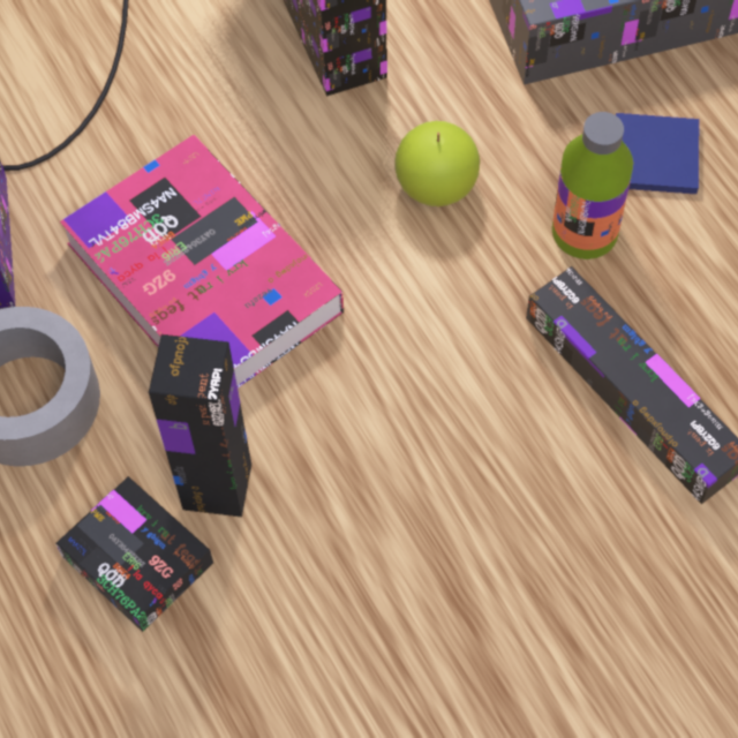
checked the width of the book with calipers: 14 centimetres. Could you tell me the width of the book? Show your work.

Real span = 14.0 cm (given)
No estimate is needed, so the answer is 14.0 cm.
